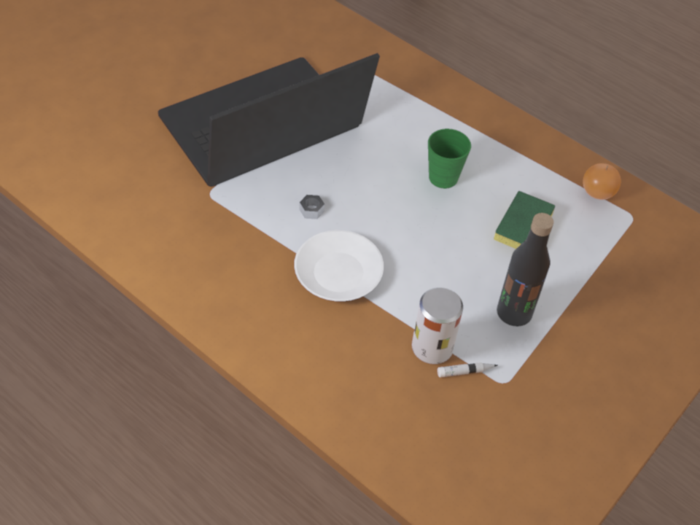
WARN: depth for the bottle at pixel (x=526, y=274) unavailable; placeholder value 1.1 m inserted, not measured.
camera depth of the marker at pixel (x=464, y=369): 1.5 m
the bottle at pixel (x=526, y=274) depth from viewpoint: 1.5 m
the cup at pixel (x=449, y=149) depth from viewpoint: 1.7 m
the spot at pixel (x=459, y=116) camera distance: 1.9 m
